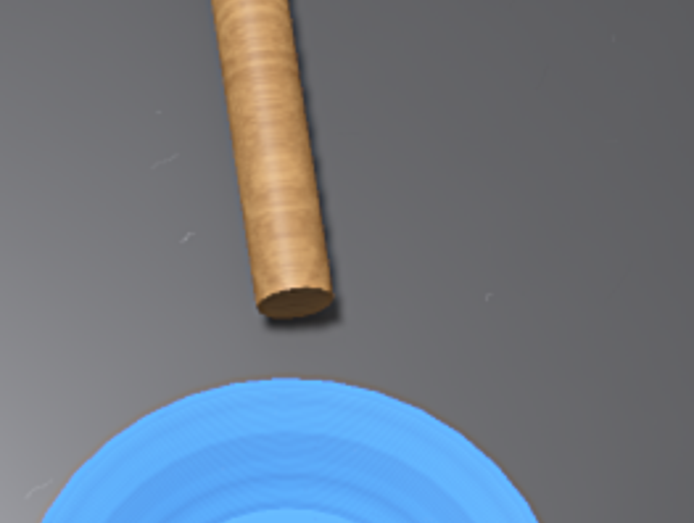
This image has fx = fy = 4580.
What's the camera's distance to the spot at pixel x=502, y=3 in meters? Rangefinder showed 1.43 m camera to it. 1.43 m.
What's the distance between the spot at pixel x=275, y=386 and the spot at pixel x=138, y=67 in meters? 0.12 m.
